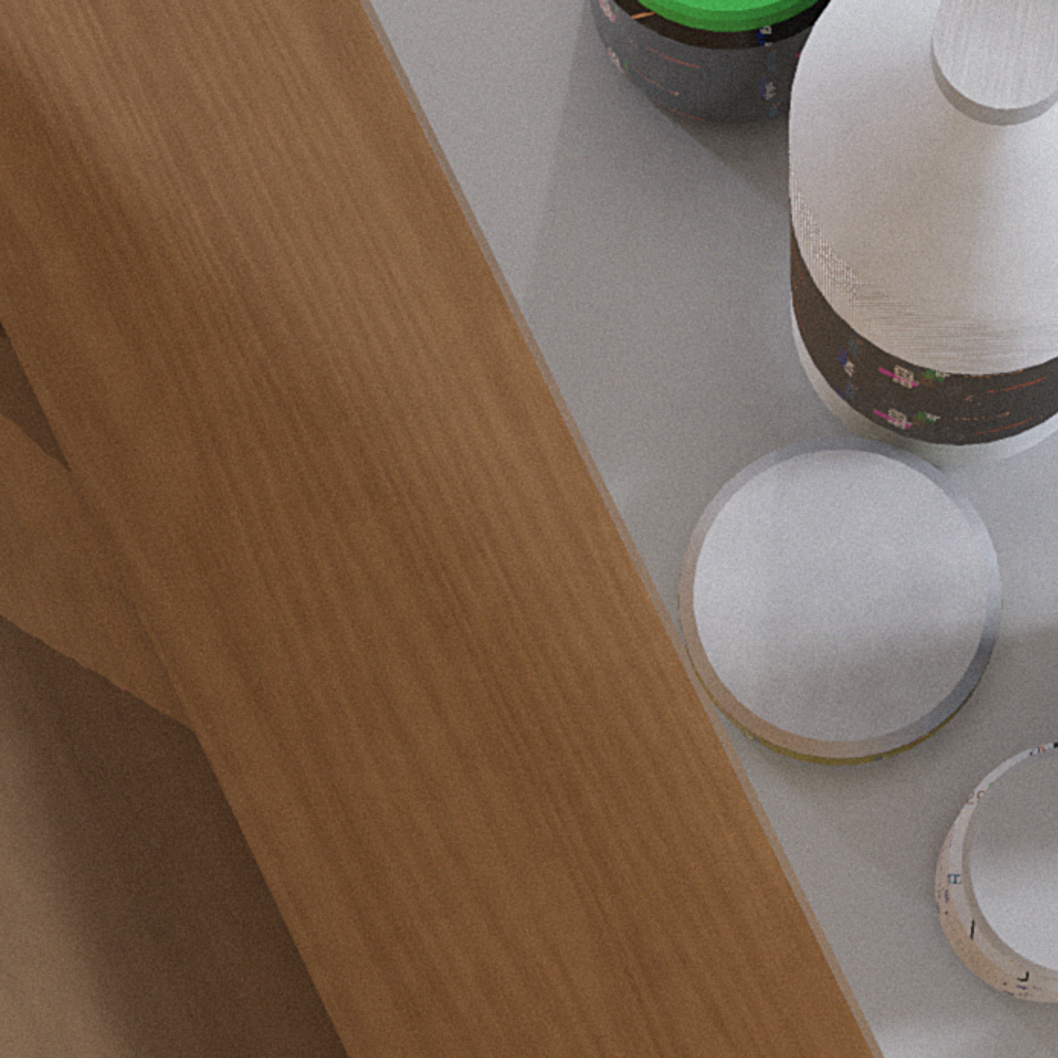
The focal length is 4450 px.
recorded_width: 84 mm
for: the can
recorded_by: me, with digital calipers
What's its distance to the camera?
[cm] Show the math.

Actual size = 8.4 cm (given)
Edges: (680, 600), (1000, 600)
Size in pixels = 1000 - 680 = 320 px
Distance from the camera = focal length * actual size / size in pixels = 4450 * 8.4 / 320 = 116.8 cm
